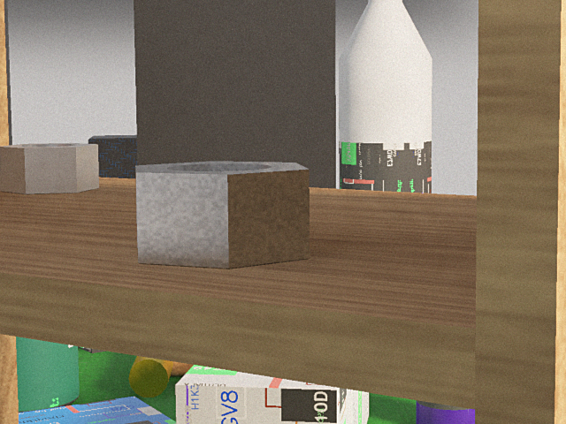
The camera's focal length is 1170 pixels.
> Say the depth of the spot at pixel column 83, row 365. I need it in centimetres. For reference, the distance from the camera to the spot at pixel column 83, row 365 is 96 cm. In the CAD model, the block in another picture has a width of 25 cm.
96 cm
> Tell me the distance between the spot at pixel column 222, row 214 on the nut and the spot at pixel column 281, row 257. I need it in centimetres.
2 cm
